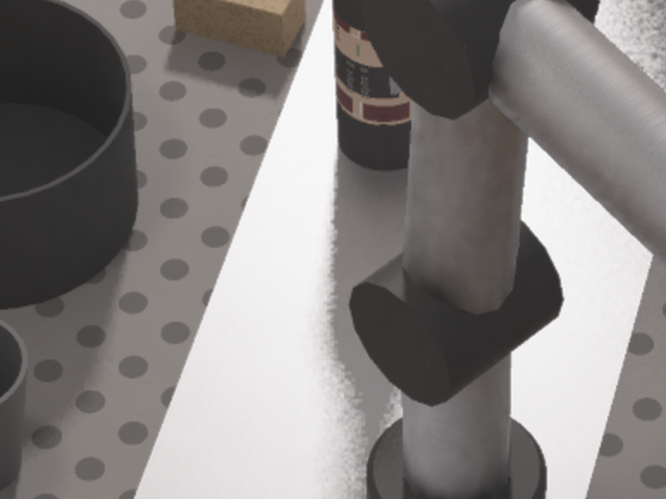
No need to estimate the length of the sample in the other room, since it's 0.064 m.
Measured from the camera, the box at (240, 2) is 2.2 m away.
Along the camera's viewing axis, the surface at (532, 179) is 2.1 m out.
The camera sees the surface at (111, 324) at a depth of 2 m.
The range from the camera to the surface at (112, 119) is 2.1 m.
